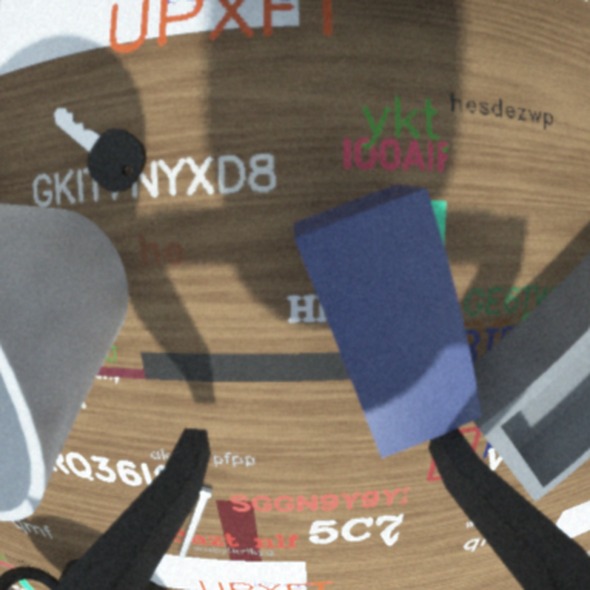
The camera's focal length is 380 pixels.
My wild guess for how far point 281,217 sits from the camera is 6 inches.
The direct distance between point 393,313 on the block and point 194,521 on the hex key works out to 5.6 inches.
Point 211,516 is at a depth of 6.4 inches.
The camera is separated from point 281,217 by 4.7 inches.
